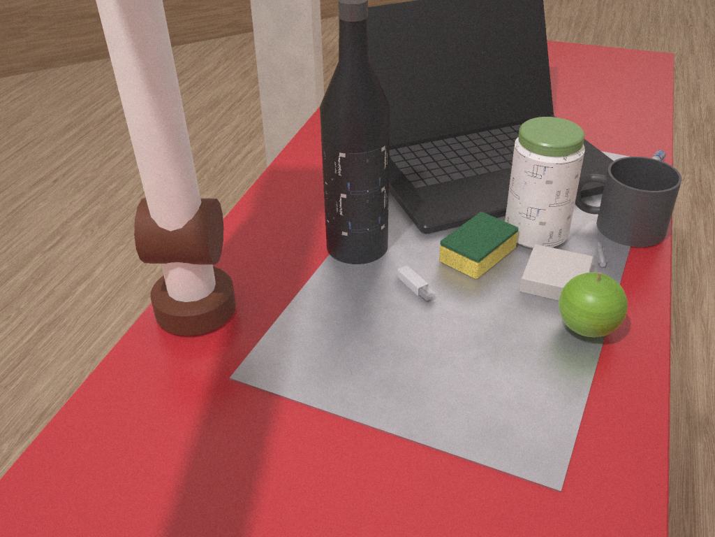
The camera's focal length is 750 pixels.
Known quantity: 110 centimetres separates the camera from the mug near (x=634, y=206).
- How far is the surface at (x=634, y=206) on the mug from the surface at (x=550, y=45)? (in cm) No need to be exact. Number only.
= 83
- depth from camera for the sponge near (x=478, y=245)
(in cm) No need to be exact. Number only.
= 108
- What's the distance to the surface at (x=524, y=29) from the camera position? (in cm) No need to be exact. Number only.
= 141
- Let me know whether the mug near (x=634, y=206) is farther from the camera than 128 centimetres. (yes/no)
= no
